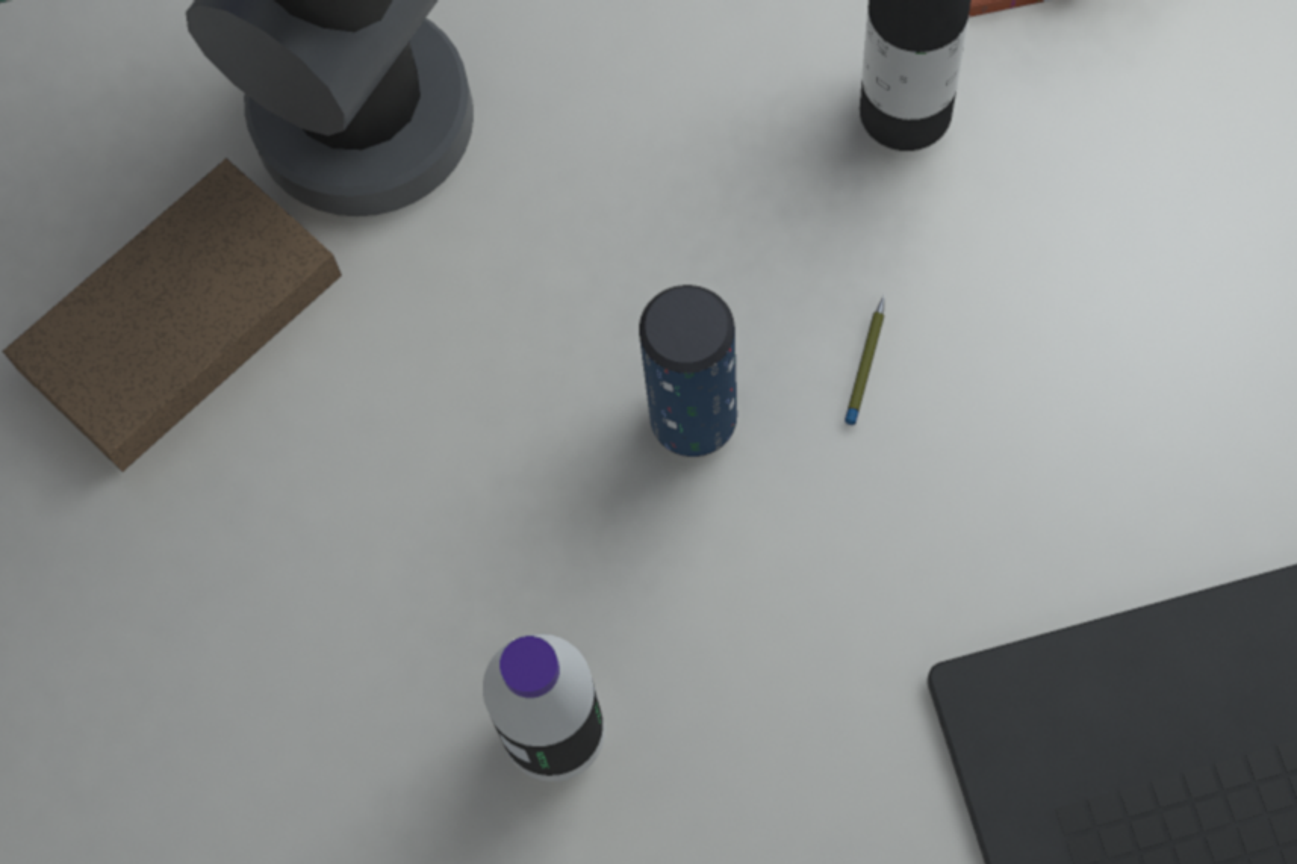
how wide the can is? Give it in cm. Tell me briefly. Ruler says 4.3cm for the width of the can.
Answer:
The can has a width of 4.3cm.
